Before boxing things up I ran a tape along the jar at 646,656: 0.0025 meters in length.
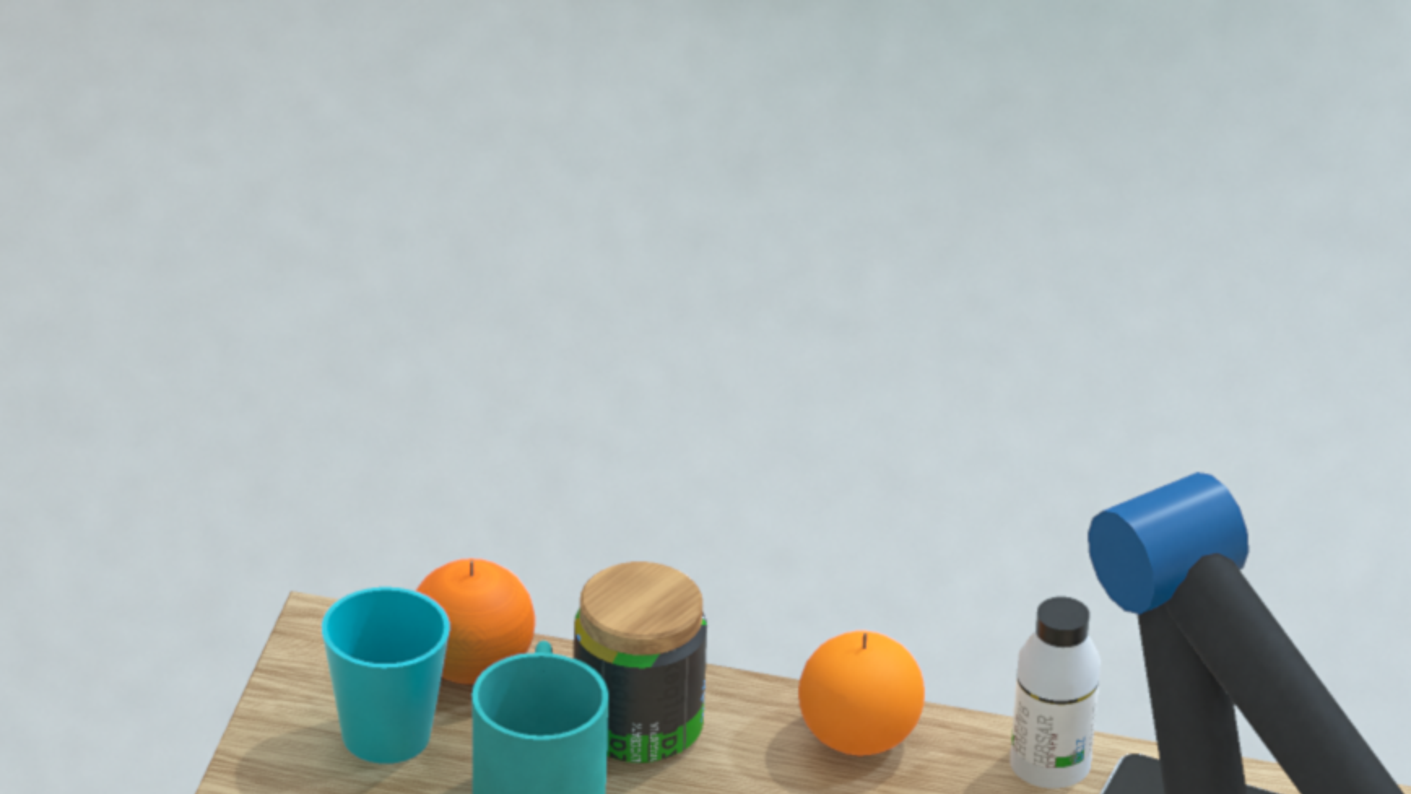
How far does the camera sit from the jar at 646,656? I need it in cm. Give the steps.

0.0025 meters can't be right, so I'll go by the picture.
Actual size ~ 11.4 cm
Endpoints: (640, 562), (640, 762)
Size in pixels = 762 - 562 = 200 px
Focal length ~ 5840 px
Depth = focal length * actual size / size in pixels = 5840 * 11.4 / 200 = 332.9 cm
